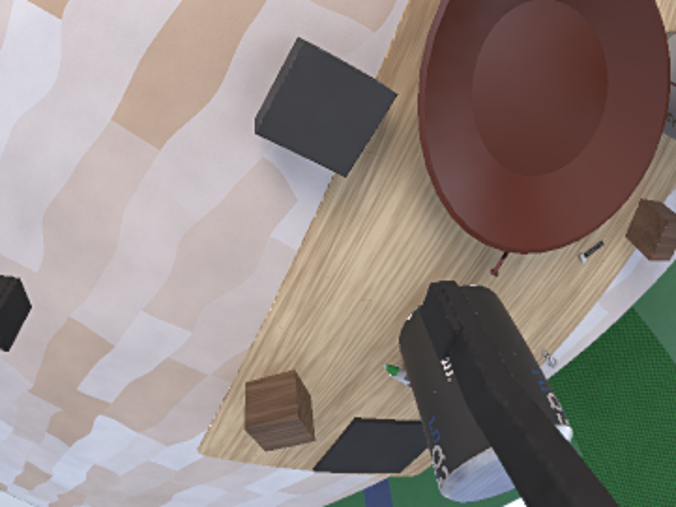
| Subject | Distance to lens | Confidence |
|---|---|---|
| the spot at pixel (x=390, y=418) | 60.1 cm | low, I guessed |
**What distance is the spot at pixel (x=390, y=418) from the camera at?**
32.3 cm

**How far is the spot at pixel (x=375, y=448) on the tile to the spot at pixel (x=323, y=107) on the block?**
30.6 cm

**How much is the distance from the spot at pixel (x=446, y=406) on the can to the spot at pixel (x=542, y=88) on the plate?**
16.2 cm

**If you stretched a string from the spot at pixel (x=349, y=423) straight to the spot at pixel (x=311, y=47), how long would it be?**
28.4 cm

